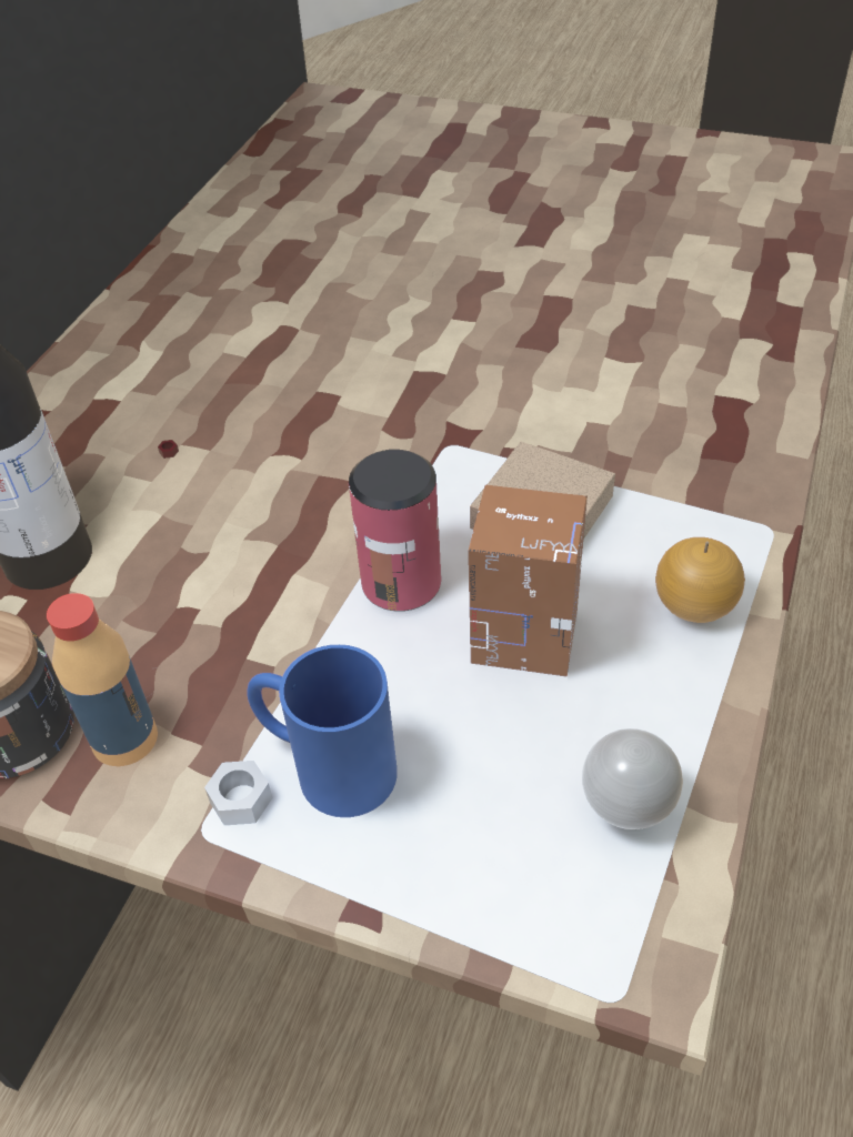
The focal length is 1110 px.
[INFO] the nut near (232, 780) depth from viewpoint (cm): 78.3
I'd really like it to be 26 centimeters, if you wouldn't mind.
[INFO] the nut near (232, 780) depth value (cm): 78.3
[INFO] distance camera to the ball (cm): 71.1
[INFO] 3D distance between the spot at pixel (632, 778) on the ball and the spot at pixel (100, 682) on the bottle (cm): 35.5
